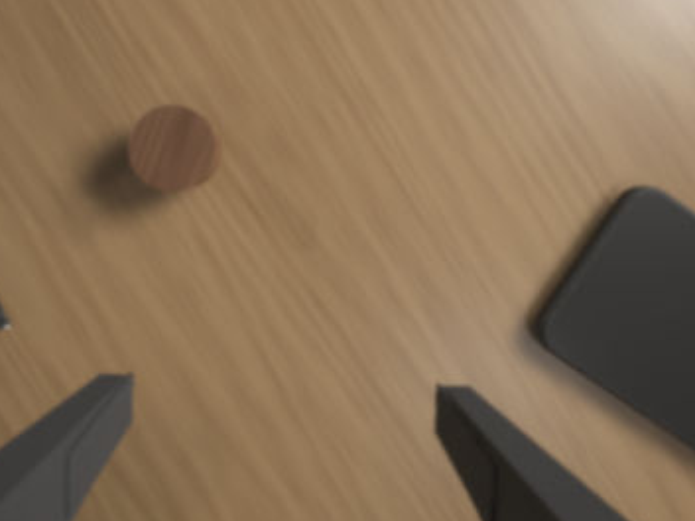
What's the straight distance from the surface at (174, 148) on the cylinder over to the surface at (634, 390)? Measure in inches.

7.1

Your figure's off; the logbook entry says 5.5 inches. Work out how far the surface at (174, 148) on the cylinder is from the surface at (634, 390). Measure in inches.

5.5

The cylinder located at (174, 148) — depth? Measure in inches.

5.5

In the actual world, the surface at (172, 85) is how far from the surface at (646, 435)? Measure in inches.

6.6

